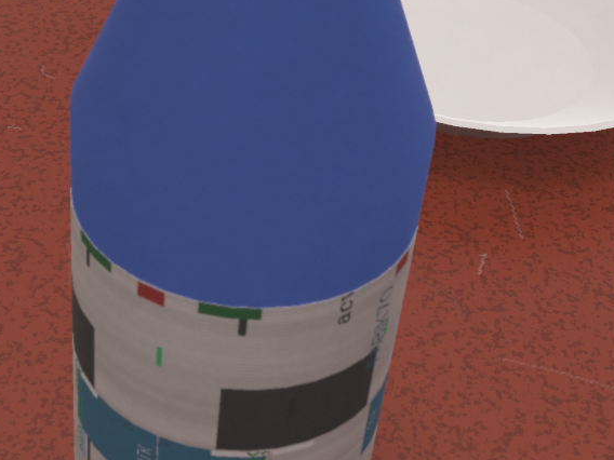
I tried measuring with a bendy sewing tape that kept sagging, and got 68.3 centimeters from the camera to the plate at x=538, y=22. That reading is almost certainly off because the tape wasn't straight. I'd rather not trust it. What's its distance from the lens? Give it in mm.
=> About 424 millimetres
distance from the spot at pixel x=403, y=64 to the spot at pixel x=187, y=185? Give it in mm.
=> About 33 millimetres
